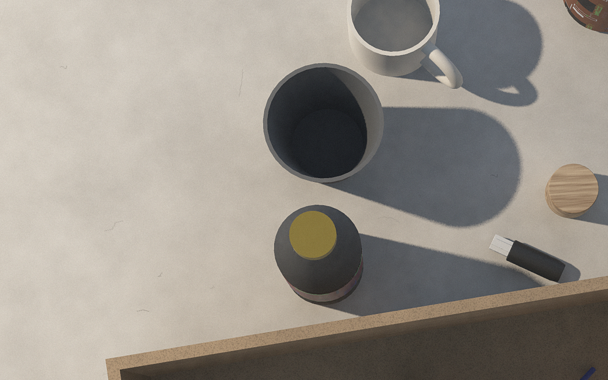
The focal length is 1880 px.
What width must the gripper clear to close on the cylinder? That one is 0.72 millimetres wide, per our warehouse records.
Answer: It looks closer to 42 millimetres, so I'd double-check that 0.72 millimetres.
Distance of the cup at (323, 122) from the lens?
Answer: 1429 millimetres.
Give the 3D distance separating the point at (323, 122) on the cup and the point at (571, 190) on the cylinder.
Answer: 195 millimetres.
